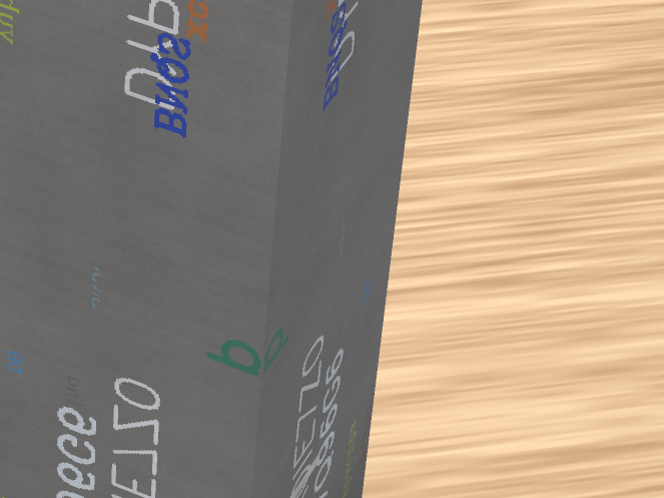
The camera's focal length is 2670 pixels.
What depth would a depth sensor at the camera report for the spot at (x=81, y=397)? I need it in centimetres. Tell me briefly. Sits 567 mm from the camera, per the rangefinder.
That's 56.7 centimetres.

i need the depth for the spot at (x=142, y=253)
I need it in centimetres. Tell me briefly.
It's 53.3 centimetres away.

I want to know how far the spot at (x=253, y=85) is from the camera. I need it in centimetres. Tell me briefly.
It's 49.4 centimetres away.

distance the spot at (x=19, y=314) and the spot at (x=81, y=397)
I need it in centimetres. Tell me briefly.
2.3 centimetres

